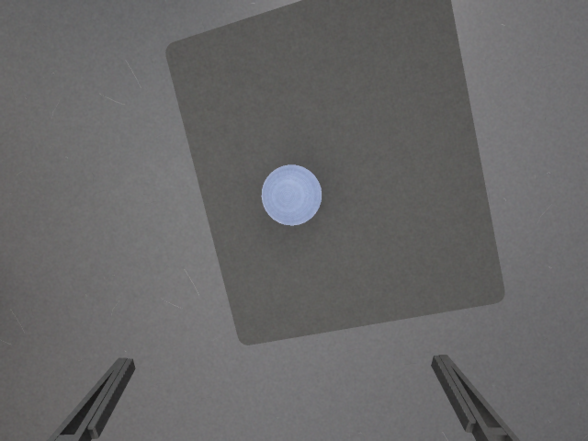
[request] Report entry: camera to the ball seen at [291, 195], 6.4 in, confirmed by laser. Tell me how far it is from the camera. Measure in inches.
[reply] 6.4 in.
